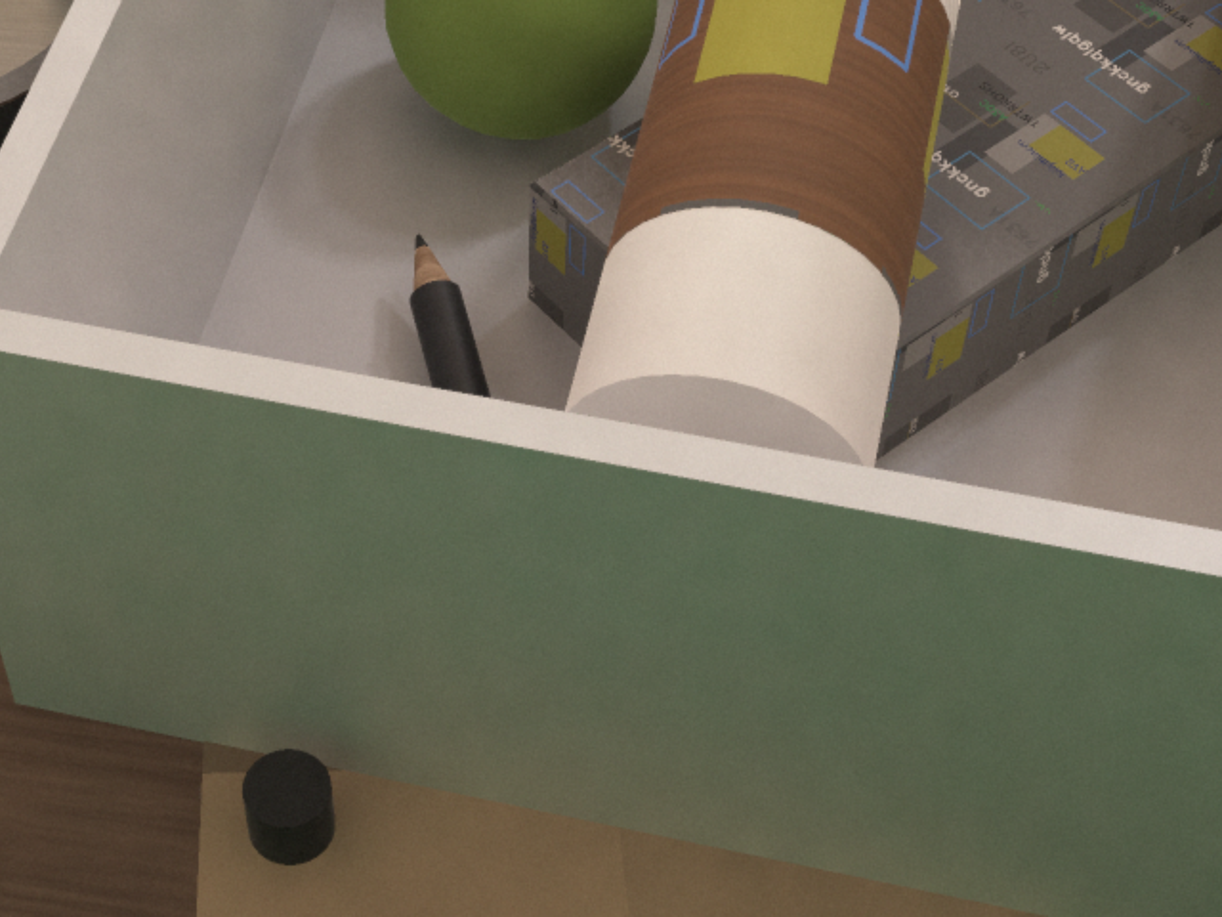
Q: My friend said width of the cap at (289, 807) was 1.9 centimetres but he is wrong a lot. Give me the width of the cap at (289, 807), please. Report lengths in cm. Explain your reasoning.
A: Depth ≈ 49.1 cm
Edge pixels: (244, 812), (334, 802)
Span in pixels = √((334 - 244)² + (812 - 802)²) = 91 px
Focal length ≈ 2490 px
Actual span = depth · span in pixels / focal length = 49.1 · 91 / 2490 = 1.8 cm
